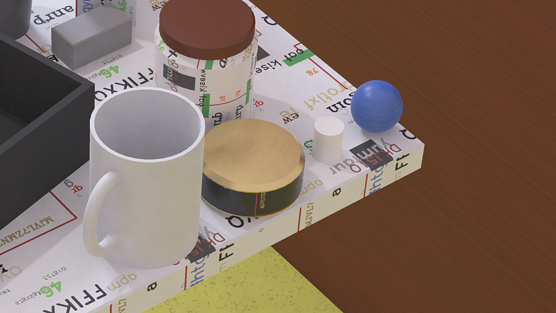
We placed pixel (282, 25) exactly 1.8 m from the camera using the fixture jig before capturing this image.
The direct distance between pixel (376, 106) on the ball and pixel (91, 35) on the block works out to 0.21 m.
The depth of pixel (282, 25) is 1.8 m.
